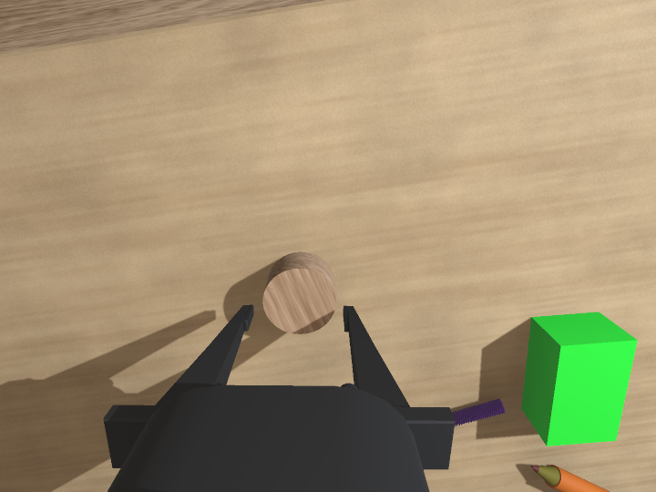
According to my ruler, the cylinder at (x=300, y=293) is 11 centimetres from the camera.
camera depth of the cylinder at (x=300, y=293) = 11 centimetres
